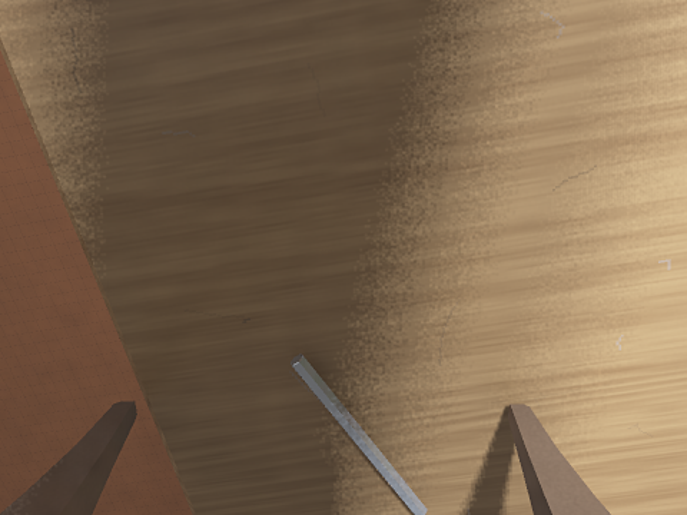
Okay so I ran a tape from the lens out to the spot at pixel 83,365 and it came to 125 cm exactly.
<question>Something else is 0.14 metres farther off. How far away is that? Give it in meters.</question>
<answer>1.39</answer>
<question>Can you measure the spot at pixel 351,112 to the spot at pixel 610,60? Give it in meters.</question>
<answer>0.043</answer>
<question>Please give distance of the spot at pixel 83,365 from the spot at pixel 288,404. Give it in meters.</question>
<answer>1.228</answer>
